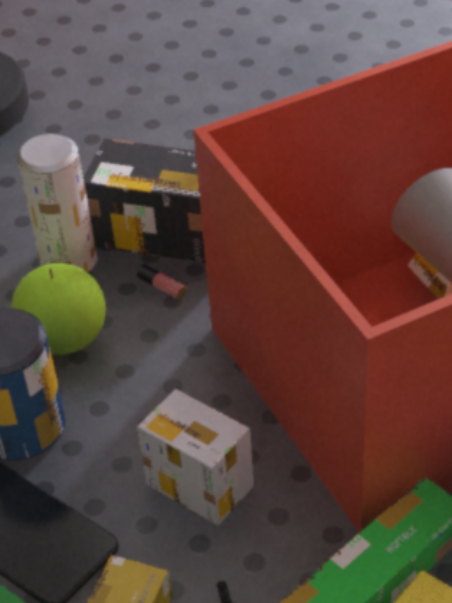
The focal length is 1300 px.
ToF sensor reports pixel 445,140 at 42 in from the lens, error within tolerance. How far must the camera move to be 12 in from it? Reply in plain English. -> Going by the figure you gave, it's 30 in.
